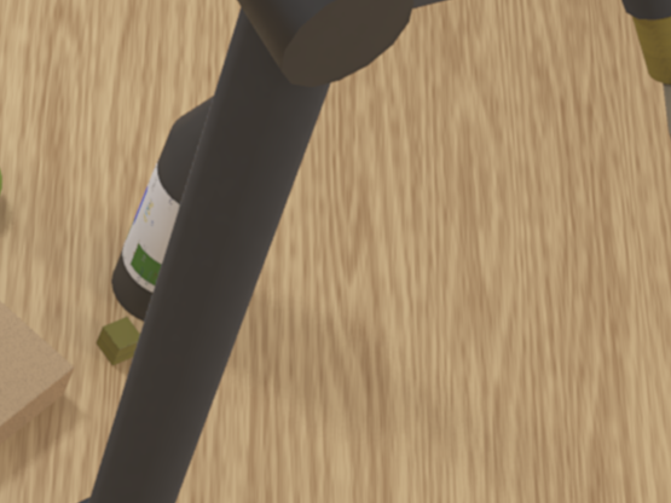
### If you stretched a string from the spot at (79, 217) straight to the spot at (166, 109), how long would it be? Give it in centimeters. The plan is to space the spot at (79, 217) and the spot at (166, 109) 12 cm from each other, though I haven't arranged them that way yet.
Taking depth into account, the spot at (79, 217) and the spot at (166, 109) are 16 cm apart.

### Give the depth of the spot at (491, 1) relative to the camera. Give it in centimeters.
The distance between the lens and the spot at (491, 1) is 231 cm.

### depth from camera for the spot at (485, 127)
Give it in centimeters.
Measured from the camera, the spot at (485, 127) is 220 cm away.

